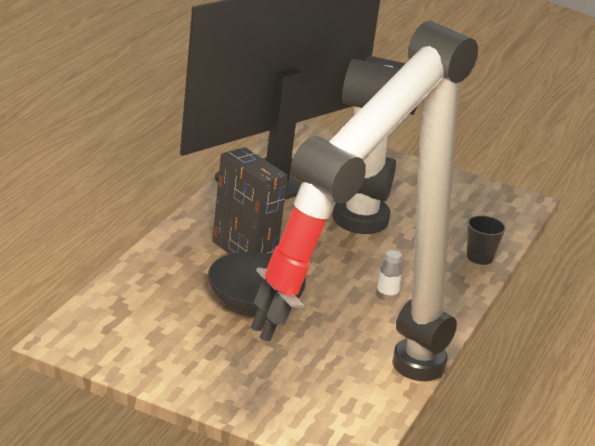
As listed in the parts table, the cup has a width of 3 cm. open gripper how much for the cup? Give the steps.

Physical size ≈ 3.0 cm (as stated)
So the width is 3.0 cm.
